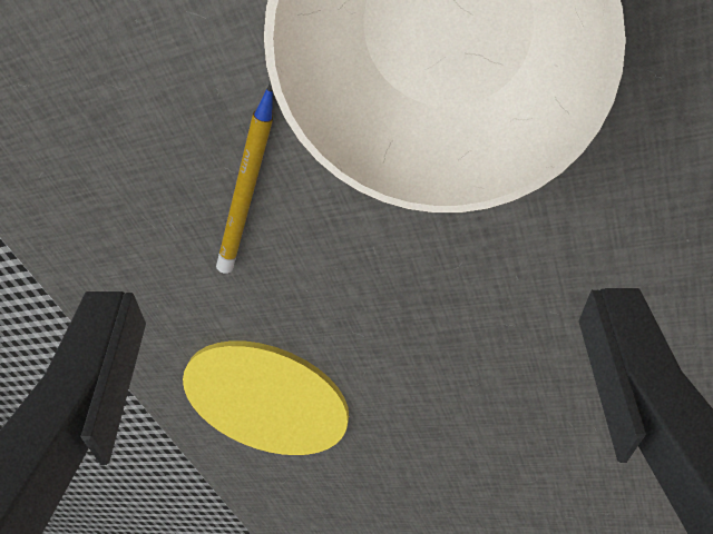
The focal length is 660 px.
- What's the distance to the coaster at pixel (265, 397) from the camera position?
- 38.4cm
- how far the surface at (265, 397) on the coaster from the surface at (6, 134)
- 19.4cm
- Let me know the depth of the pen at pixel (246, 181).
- 27.7cm
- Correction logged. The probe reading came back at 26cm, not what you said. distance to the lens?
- 26cm
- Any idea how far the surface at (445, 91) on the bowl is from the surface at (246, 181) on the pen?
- 8.7cm
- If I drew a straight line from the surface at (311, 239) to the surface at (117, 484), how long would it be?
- 184.2cm
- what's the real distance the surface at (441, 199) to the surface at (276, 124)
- 7.3cm
